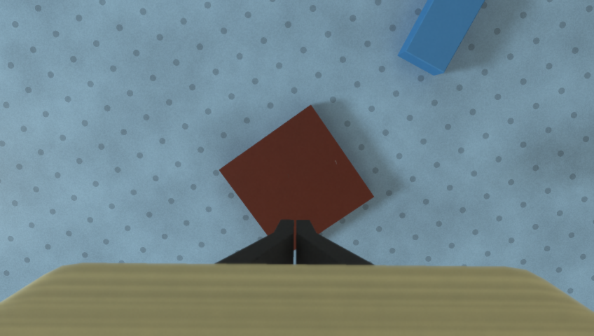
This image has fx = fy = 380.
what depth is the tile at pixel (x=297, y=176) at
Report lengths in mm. Its depth is about 210mm.
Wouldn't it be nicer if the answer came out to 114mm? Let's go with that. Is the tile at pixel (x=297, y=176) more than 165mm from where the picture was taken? yes
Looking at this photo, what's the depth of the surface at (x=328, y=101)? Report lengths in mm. 213mm, roughly.
